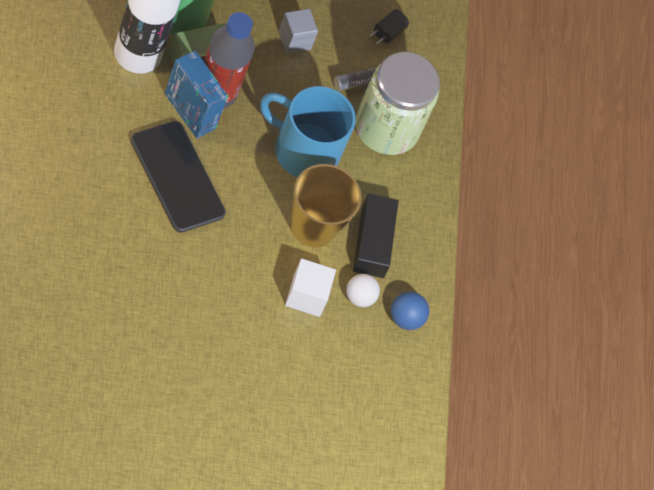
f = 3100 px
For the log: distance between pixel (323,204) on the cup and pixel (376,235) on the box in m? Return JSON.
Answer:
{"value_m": 0.08}
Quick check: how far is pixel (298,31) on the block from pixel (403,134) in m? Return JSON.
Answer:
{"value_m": 0.19}
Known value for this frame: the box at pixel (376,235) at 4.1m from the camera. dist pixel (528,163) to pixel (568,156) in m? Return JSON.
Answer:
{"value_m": 0.07}
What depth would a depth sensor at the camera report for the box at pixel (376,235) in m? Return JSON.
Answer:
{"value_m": 4.1}
